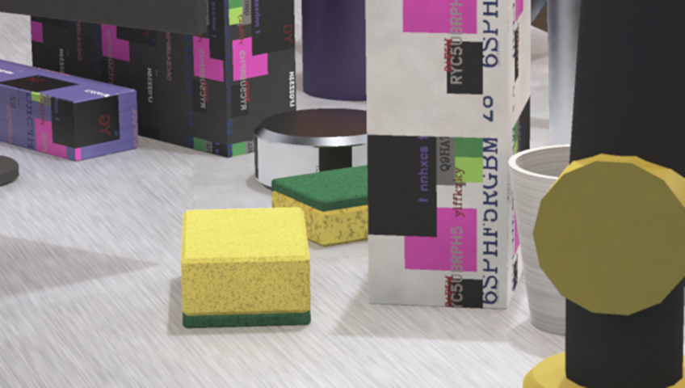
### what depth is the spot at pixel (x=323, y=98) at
roughly 169.9cm

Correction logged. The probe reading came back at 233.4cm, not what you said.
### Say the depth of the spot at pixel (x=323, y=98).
233.4cm

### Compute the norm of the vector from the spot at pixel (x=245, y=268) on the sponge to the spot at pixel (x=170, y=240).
roughly 22.9cm

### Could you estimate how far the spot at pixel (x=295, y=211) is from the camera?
roughly 175.9cm

